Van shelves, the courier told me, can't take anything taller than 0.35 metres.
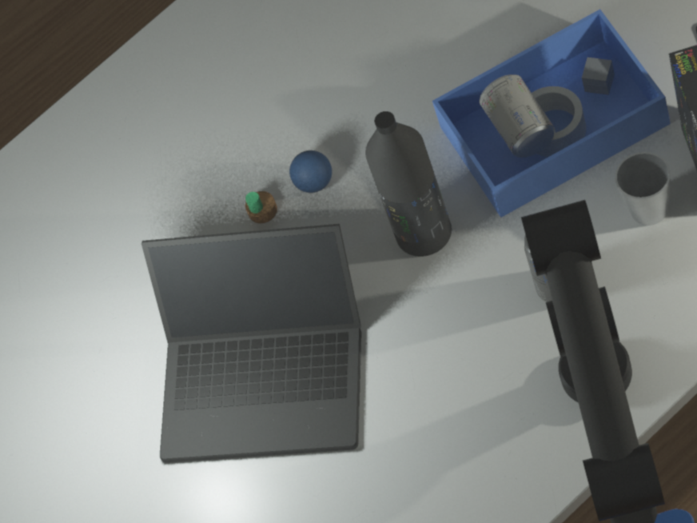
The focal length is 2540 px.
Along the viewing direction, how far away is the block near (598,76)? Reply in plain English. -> Its depth is about 3.92 metres.
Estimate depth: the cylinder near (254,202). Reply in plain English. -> About 3.92 metres from the camera.
